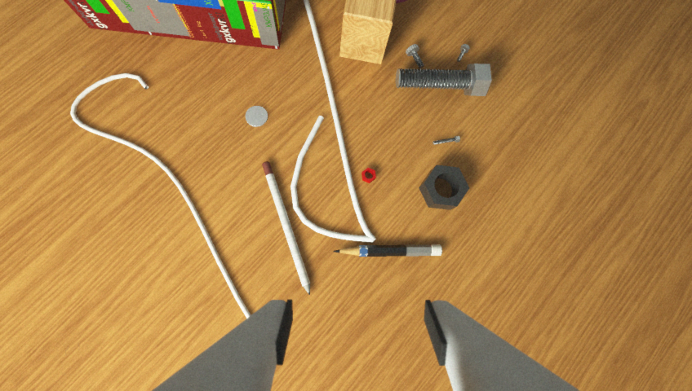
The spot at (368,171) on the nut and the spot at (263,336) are 273 millimetres apart.
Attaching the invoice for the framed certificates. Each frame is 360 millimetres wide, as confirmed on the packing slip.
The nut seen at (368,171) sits 364 millimetres from the camera.
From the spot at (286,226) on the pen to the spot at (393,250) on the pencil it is 103 millimetres.
